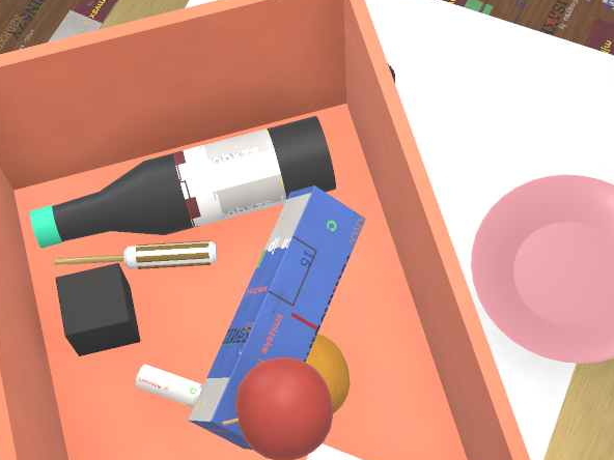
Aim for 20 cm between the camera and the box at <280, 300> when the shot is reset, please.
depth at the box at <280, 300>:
79.6 cm
